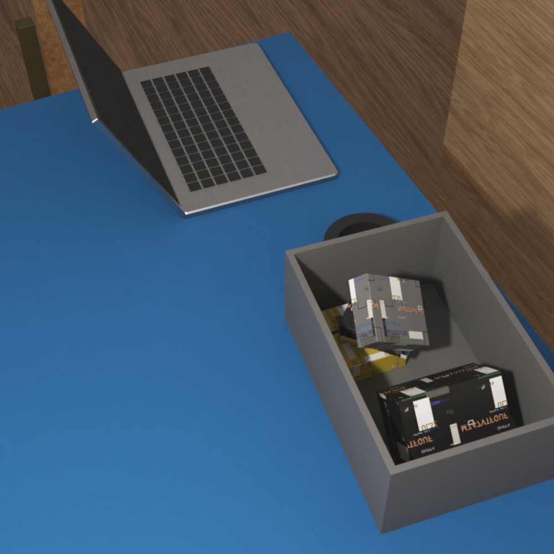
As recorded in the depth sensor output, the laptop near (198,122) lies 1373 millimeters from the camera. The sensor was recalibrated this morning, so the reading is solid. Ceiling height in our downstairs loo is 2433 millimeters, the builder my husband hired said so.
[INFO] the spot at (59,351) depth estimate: 1110 millimeters
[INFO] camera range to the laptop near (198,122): 1373 millimeters
